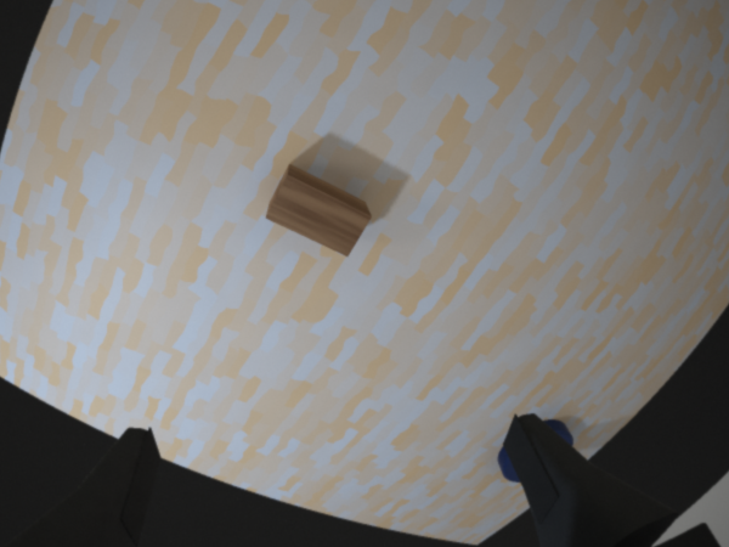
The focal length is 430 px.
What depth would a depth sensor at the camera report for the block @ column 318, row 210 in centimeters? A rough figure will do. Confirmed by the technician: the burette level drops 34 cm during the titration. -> About 26 cm.
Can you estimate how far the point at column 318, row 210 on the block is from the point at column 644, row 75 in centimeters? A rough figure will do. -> About 28 cm.
